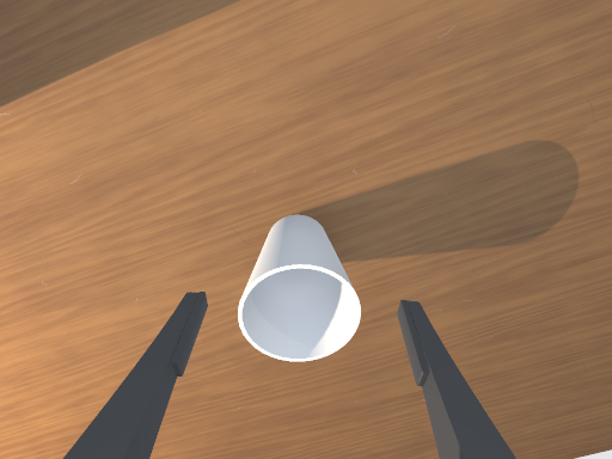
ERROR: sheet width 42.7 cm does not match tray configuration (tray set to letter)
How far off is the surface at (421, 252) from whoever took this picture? It's about 33.2 cm away.
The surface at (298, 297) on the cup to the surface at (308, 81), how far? approx 18.2 cm
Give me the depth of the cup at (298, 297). I'd estimate 29.3 cm.
